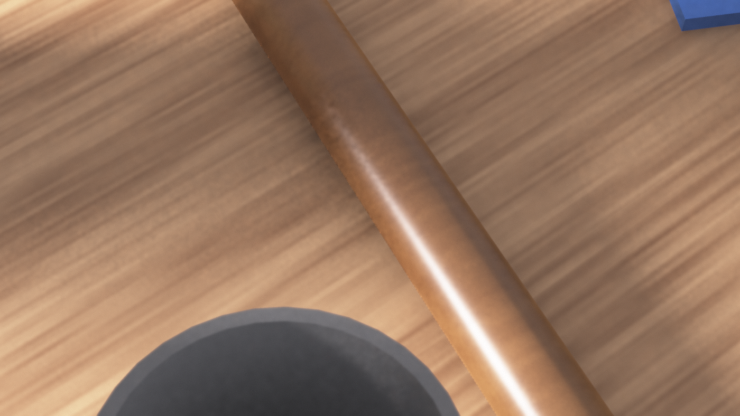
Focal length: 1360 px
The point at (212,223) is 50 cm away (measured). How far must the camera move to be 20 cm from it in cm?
30 cm
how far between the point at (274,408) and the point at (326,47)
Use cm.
approx. 19.7 cm
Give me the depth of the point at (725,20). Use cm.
approx. 55.5 cm
